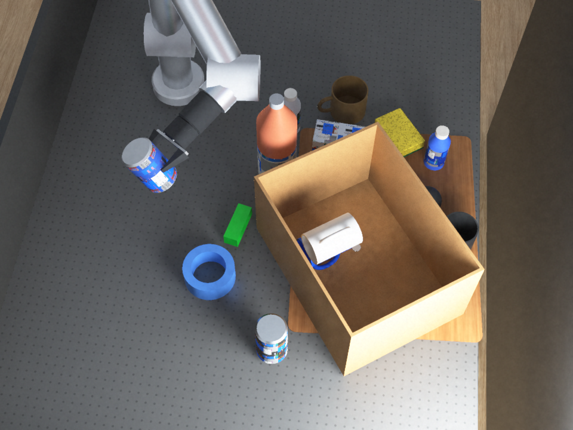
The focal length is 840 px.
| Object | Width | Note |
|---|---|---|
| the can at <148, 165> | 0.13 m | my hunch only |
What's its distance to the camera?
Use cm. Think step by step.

True span ~ 7.2 cm
Endpoints: (137, 177), (162, 152)
Apparent span = sqrt((162 - 137)**2 + (177 - 152)**2) = 35 px
Depth = focal length * true span / apparent span = 840 * 7.2 / 35 = 172.8 cm
